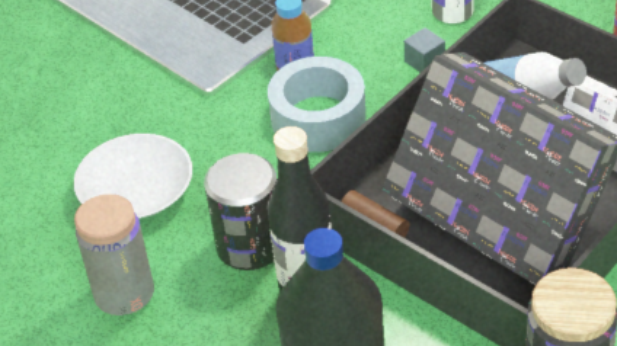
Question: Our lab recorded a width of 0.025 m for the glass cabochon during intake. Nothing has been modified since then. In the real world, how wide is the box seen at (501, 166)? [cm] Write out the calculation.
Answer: Depth ≈ 144.8 cm
Endpoints: (409, 119), (590, 217)
Size in the image = √((590 - 409)² + (217 - 119)²) = 206 px
Focal length ≈ 1400 px
Actual size = depth × size in the image / focal length = 144.8 × 206 / 1400 = 21.3 cm
